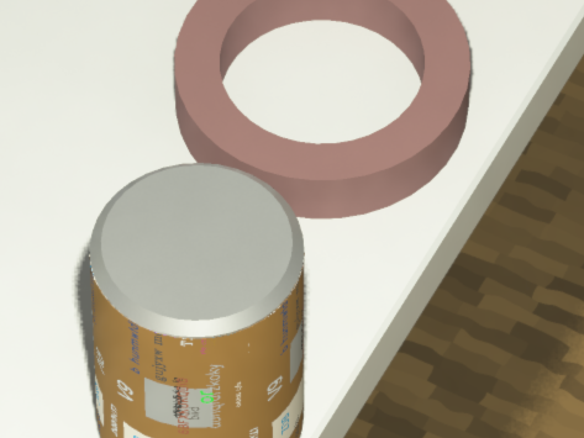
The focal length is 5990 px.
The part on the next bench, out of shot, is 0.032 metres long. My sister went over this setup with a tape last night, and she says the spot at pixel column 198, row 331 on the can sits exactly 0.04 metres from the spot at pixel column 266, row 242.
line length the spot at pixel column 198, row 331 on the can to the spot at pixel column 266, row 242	0.04 metres.
